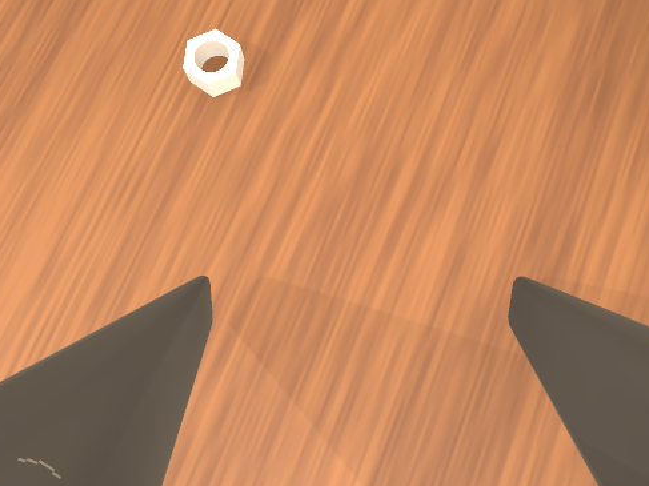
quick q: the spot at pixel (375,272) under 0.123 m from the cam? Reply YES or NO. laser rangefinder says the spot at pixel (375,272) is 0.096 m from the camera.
YES
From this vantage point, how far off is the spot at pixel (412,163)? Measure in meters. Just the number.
0.1
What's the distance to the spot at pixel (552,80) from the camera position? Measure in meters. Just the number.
0.103
